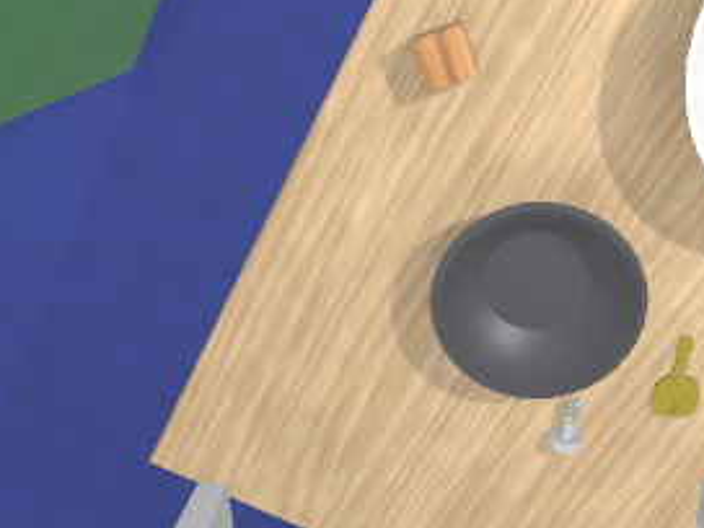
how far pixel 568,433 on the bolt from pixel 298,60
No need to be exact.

Around 0.76 metres.

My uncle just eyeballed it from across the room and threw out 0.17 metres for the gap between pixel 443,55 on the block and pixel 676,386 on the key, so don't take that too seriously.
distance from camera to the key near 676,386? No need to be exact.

Around 0.47 metres.

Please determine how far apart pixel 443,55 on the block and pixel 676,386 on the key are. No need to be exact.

Around 0.24 metres.

